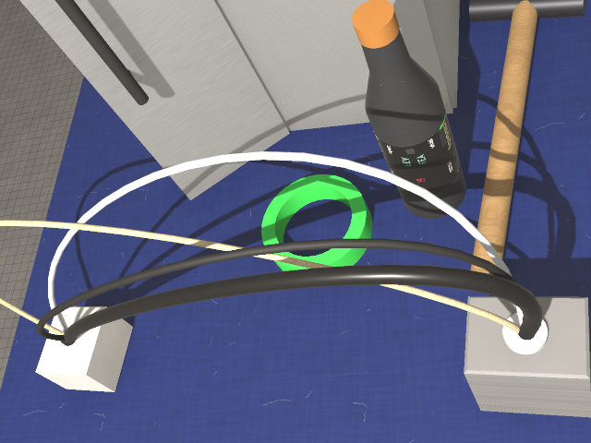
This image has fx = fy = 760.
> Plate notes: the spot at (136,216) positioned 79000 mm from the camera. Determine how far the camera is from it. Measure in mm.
Roughly 818 mm. The 79000 mm figure must have the wrong number or unit.
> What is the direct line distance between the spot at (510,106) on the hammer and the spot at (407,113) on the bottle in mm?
~169 mm
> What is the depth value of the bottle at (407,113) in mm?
~574 mm
